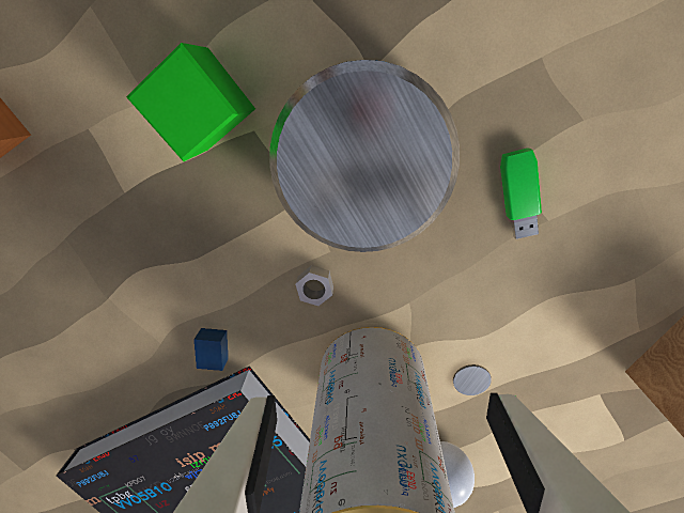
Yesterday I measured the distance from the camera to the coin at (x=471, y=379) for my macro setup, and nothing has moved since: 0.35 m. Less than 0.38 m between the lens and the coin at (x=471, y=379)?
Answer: yep
